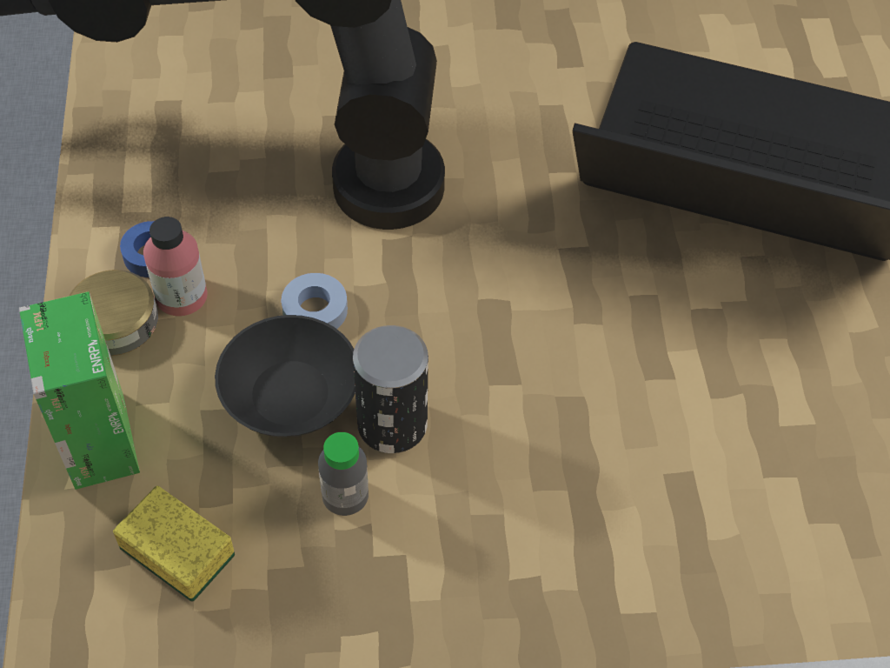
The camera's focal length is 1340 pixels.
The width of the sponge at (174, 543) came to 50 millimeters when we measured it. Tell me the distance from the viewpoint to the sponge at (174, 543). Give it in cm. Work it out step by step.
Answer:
Physical size = 5.0 cm (given)
Endpoints: (152, 572), (196, 512)
Size in pixels = √((196 − 152)² + (572 − 512)²) = 74 px
Distance from the camera = focal length × physical size ÷ size in pixels = 1340 × 5.0 ÷ 74 = 90.5 cm
